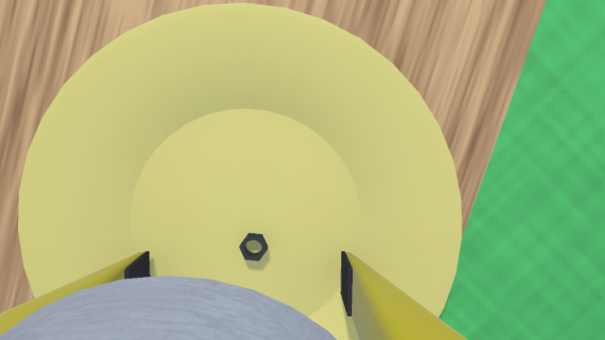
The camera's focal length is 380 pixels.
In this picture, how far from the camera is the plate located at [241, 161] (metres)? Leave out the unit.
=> 0.152
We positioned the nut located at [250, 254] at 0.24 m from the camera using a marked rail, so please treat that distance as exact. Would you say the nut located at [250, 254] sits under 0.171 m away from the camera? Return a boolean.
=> false
